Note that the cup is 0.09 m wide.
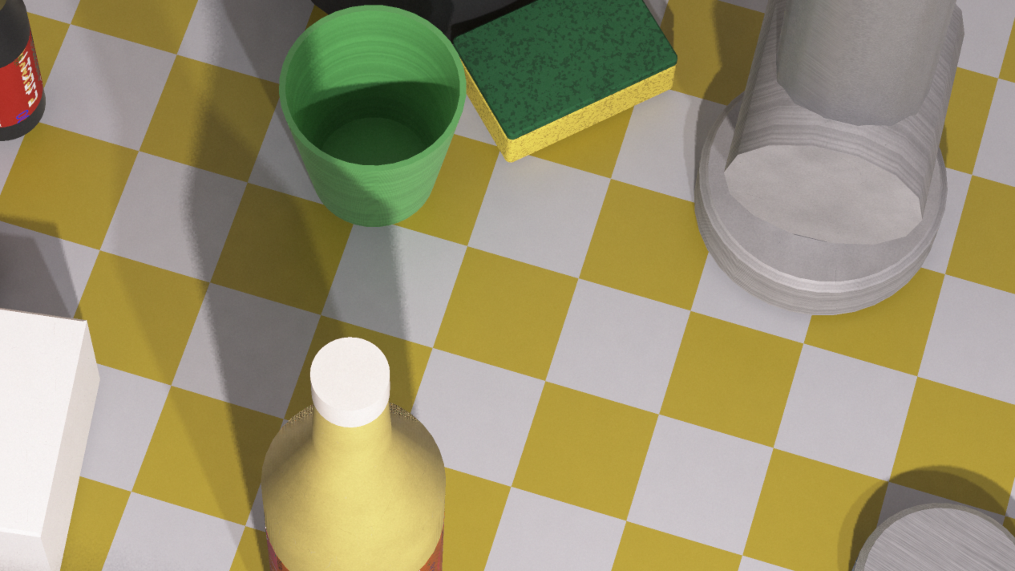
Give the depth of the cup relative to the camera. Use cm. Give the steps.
Real size ≈ 9.0 cm (given)
Edge pixels: (296, 146), (464, 76)
Size in pixels = √((464 - 296)² + (146 - 76)²) = 182 px
Focal length ≈ 3110 px
Depth = focal length × real size / size in pixels = 3110 × 9.0 / 182 = 153.8 cm
